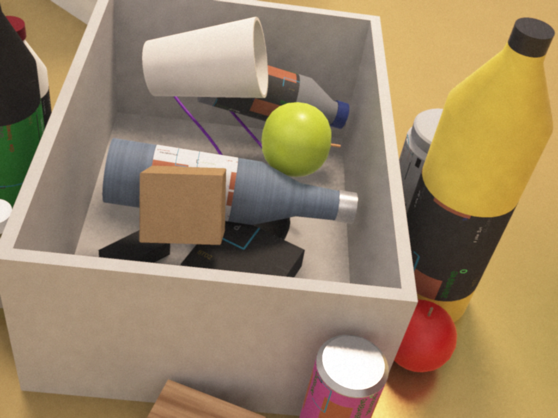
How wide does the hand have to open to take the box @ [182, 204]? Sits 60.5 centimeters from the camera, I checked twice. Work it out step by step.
Distance = 60.5 cm (from the question)
Edge pixels: (140, 203), (225, 206)
Apparent span = √((225 − 140)² + (206 − 203)²) = 85 px
Focal length ≈ 740 px
Real span = distance × apparent span ÷ focal length = 60.5 × 85 ÷ 740 = 6.9 cm
